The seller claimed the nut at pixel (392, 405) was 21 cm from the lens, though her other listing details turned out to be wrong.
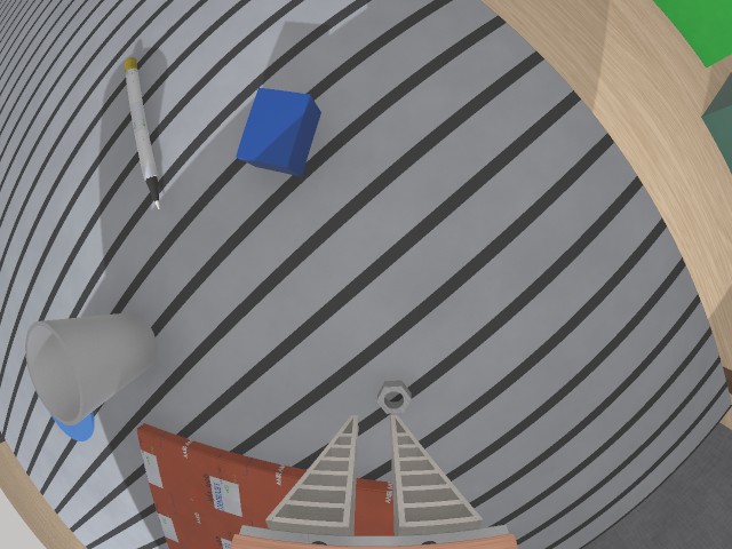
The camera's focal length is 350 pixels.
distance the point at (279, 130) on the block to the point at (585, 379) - 26 cm
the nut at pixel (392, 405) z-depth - 21.5 cm
